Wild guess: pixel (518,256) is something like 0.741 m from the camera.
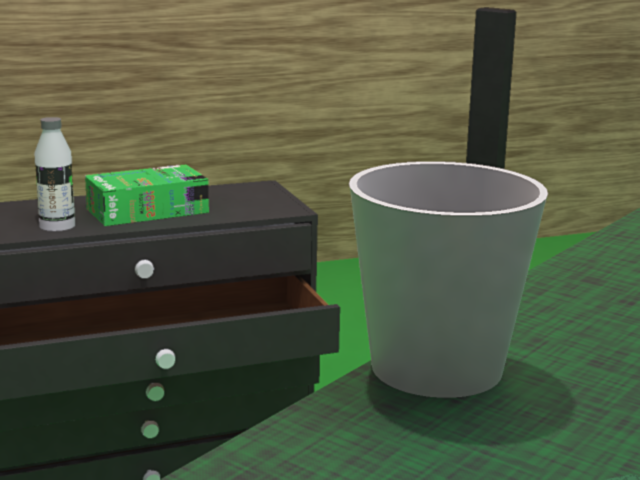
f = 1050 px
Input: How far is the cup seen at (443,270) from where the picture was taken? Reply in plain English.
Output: Roughly 0.427 m from the viewpoint.
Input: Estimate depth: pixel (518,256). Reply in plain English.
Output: Looks like 0.436 m.
